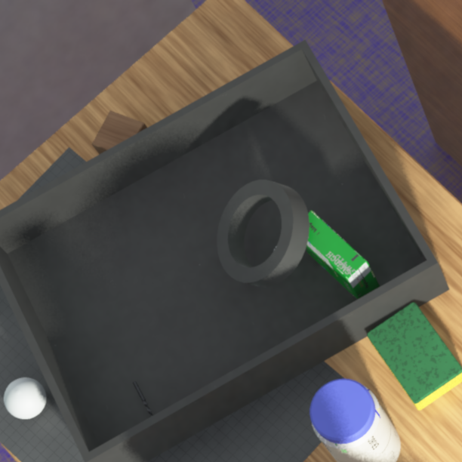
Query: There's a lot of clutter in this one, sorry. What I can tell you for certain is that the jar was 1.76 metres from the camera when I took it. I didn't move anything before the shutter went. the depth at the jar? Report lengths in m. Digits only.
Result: 1.76
